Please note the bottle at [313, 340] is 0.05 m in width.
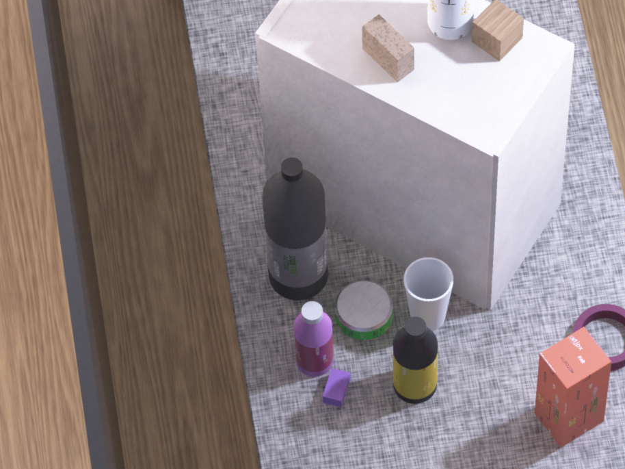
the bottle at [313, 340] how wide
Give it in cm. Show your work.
Physical size = 5.0 cm (from the question)
No estimate is needed, so the answer is 5.0 cm.
